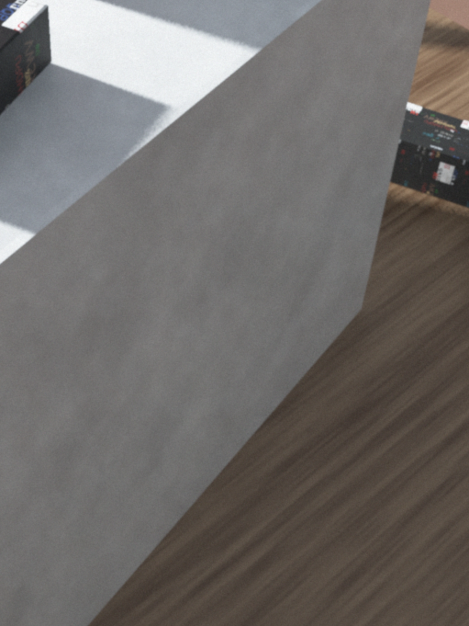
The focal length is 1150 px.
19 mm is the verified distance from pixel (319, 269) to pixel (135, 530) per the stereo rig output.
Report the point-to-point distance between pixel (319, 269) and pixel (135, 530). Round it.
It looks closer to 19 centimeters, so I'd double-check that 19 mm.

